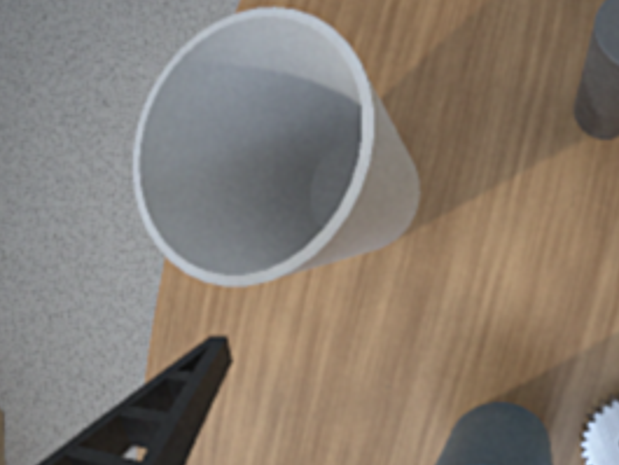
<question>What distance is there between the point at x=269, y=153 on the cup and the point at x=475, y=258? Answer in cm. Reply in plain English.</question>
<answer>Around 10.4 cm, point to point.</answer>
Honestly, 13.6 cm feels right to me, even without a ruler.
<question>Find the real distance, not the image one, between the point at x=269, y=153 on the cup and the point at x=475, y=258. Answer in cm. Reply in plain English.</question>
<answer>About 10.4 cm.</answer>
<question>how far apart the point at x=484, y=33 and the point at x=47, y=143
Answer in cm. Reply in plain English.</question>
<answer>174.8 cm or so.</answer>
